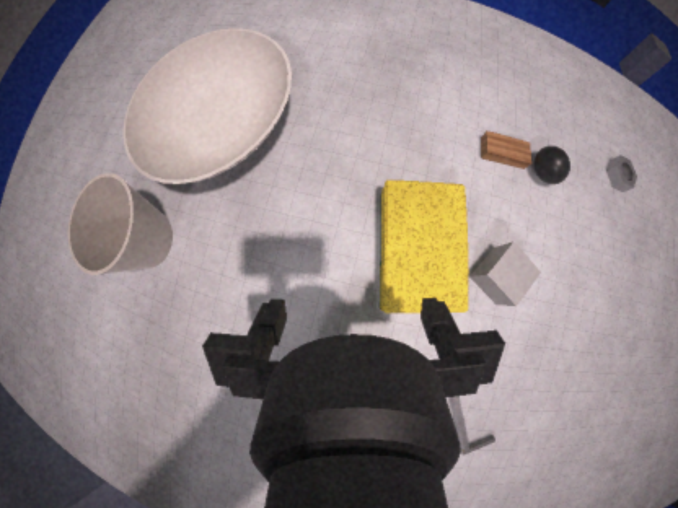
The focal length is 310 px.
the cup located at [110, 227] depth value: 23.4 cm
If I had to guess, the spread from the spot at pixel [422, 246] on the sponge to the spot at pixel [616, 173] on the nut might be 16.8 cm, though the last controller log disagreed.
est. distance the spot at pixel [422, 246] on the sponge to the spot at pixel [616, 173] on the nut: 27.7 cm
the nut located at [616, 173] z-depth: 24.4 cm
